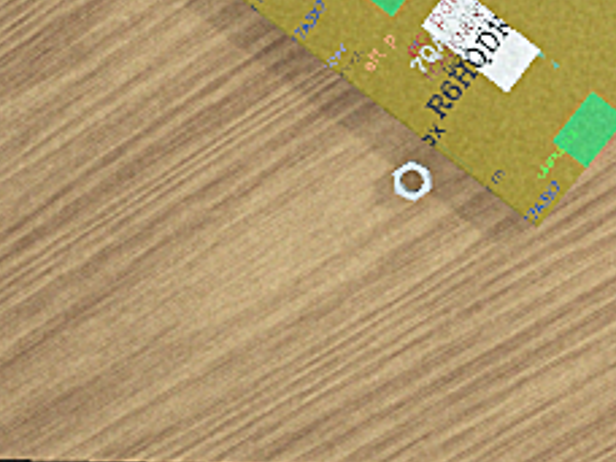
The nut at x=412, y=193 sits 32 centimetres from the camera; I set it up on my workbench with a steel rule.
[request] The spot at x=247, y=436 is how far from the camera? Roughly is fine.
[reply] 35 centimetres
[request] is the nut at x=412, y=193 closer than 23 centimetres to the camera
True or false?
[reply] false
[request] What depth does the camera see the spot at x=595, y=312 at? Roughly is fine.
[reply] 32 centimetres
